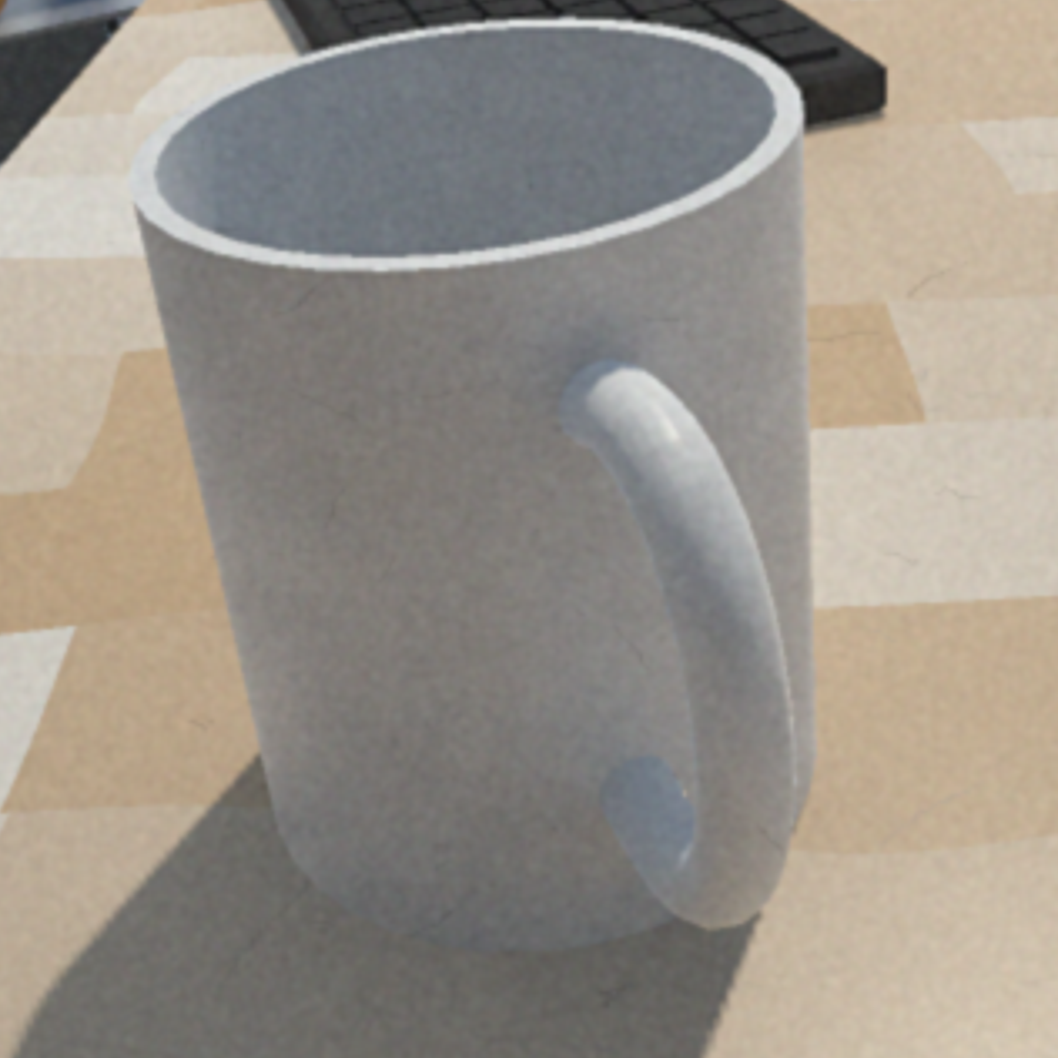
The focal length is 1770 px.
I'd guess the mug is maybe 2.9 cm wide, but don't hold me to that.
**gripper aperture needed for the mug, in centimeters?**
7.3

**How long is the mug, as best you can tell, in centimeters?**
12.3

